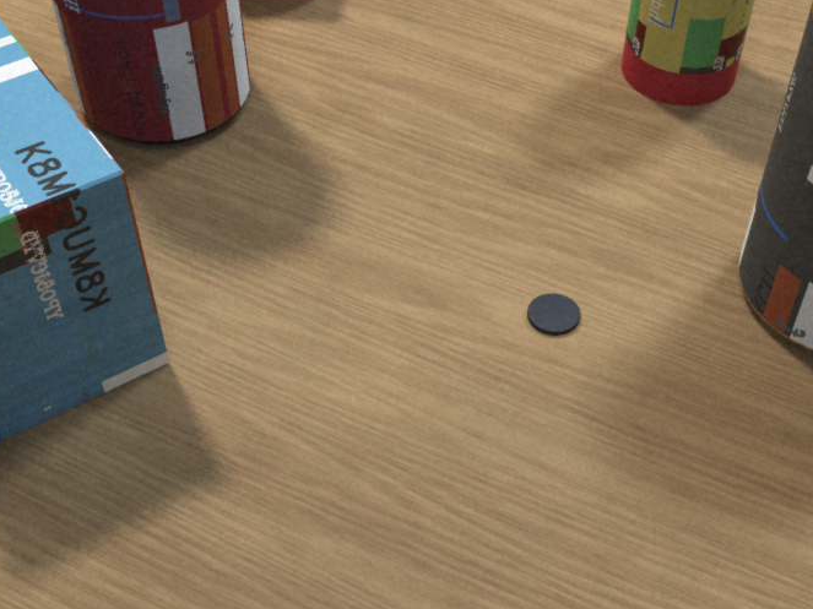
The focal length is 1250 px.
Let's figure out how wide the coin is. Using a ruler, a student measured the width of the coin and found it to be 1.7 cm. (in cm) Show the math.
Actual size ≈ 1.7 cm, as given
Answer: 1.7 cm
